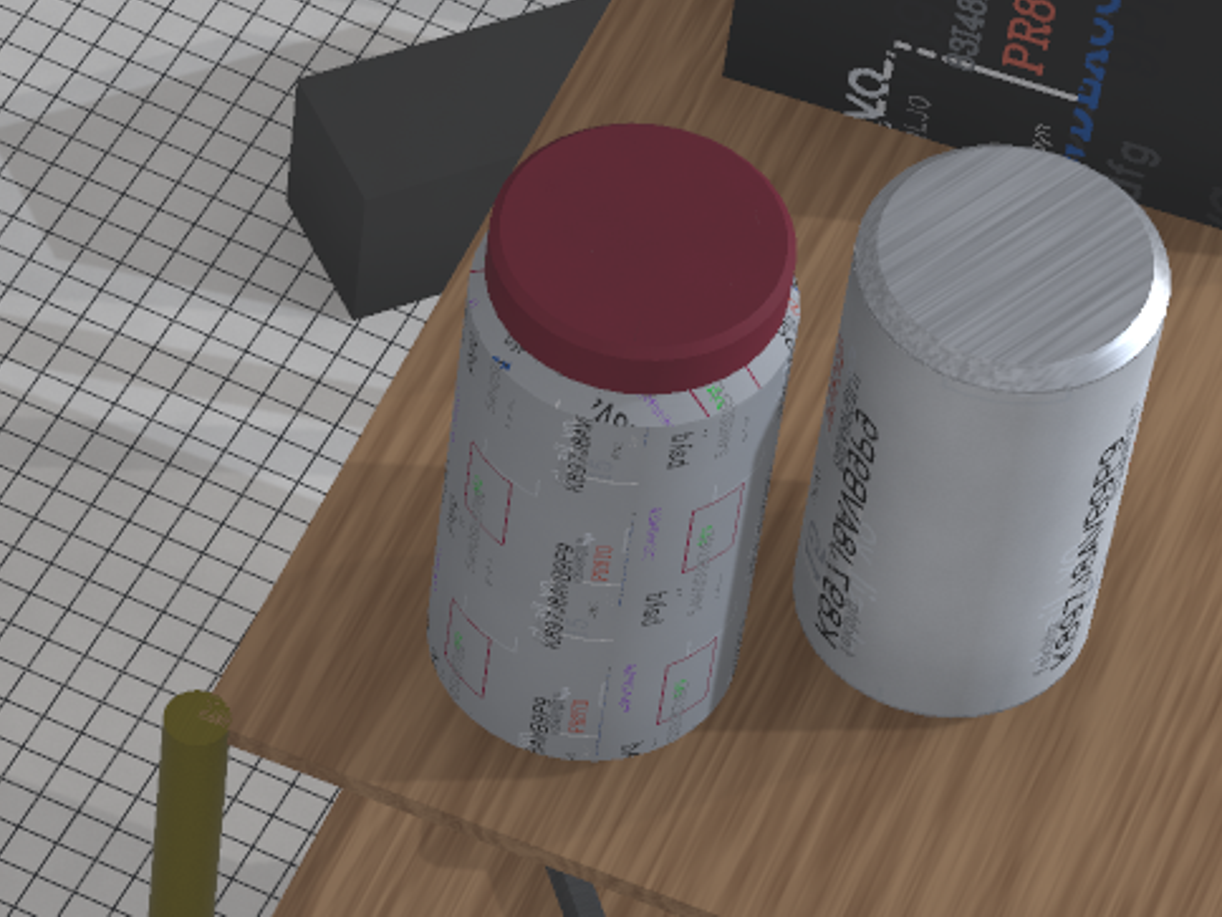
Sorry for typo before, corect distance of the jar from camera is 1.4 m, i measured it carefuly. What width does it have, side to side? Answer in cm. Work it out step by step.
Distance ≈ 140.0 cm (as stated)
Edges: (454, 415), (770, 468)
Apparent size = √((770 − 454)² + (468 − 415)²) = 320 px
Focal length ≈ 6620 px
Physical size = distance × apparent size ÷ focal length = 140.0 × 320 ÷ 6620 = 6.8 cm
